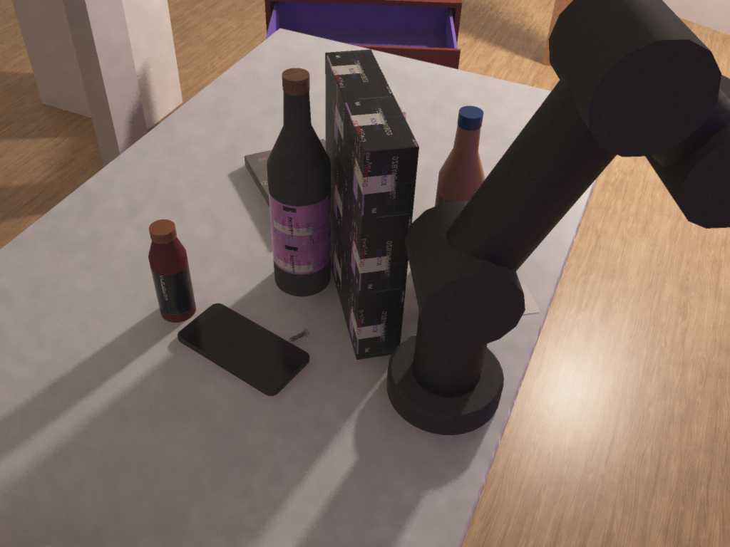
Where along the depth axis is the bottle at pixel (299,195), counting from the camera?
86.5 centimetres or so.

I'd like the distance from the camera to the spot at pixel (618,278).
Close to 219.2 centimetres.

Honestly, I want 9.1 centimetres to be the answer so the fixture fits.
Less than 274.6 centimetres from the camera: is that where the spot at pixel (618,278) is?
Yes

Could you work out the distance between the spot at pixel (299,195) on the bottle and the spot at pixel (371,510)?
Somewhere around 36.1 centimetres.

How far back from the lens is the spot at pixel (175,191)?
The depth is 113.7 centimetres.

